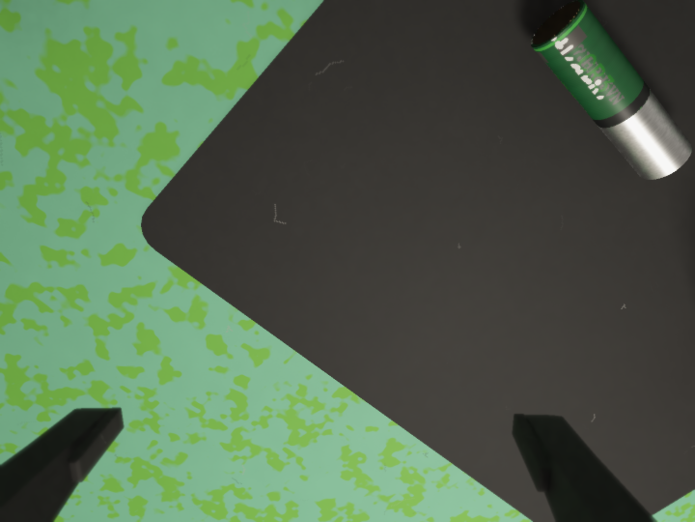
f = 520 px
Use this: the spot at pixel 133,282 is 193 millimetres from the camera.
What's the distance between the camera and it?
193 millimetres
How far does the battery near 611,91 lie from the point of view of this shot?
156 millimetres
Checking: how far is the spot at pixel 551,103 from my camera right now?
174 millimetres
